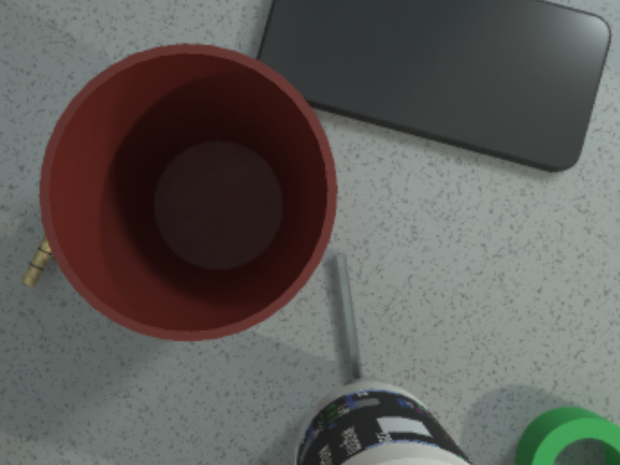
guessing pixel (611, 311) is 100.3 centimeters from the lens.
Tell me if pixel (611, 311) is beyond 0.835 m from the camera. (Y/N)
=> N
